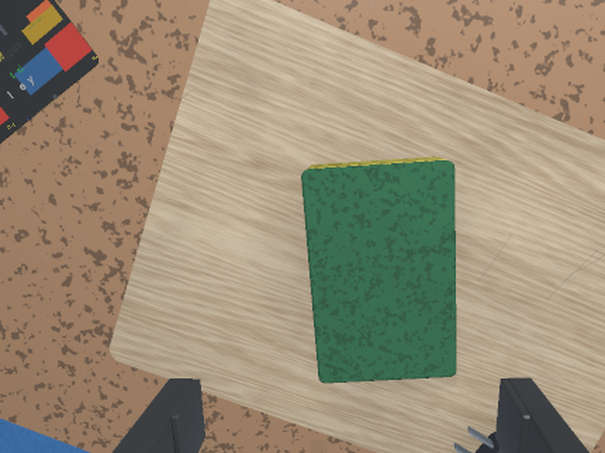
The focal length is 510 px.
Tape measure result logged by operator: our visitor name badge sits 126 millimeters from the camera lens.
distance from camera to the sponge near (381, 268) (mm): 227
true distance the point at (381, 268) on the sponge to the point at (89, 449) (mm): 211
